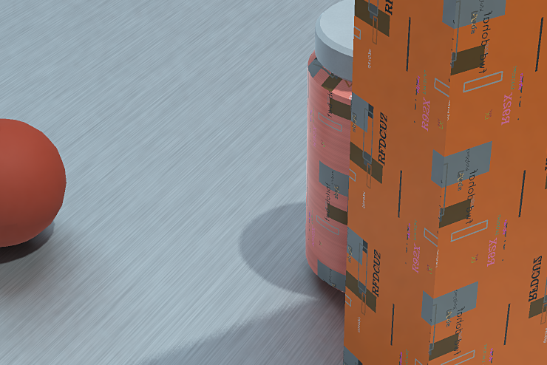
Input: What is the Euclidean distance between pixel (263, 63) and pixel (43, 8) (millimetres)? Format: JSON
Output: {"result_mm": 170}
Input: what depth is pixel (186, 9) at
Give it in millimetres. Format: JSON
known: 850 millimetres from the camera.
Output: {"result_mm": 850}
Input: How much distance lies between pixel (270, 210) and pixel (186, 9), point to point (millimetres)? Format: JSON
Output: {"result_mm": 252}
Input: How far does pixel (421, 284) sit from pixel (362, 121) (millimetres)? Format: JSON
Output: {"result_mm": 61}
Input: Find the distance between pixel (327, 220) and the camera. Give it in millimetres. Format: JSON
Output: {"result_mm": 562}
